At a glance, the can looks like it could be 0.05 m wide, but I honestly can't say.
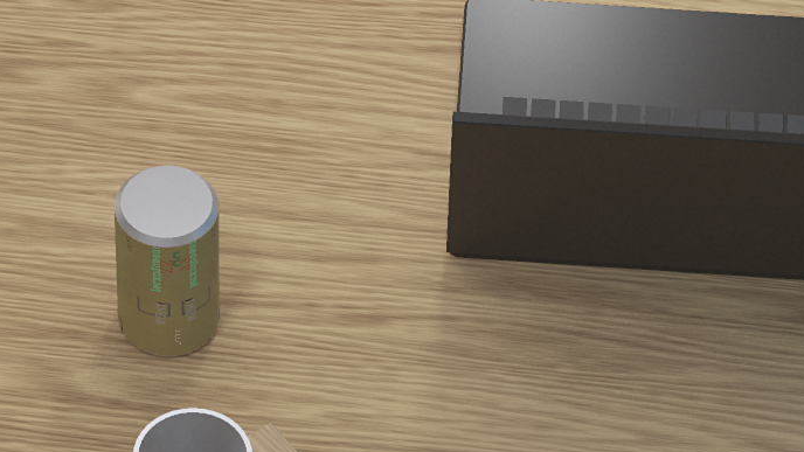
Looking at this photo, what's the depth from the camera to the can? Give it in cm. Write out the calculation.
Actual span ≈ 6.5 cm
Opposite edges: (116, 261), (219, 261)
Apparent span = 219 − 116 = 103 px
Focal length ≈ 4890 px
Distance from the camera = focal length × actual span ÷ apparent span = 4890 × 6.5 ÷ 103 = 308.6 cm
